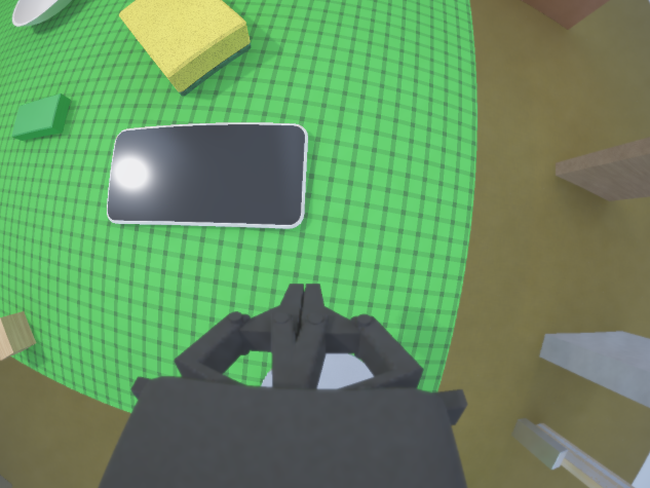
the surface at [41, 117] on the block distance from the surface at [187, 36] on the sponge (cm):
15
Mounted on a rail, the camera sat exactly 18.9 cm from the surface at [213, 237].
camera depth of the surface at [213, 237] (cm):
18.9
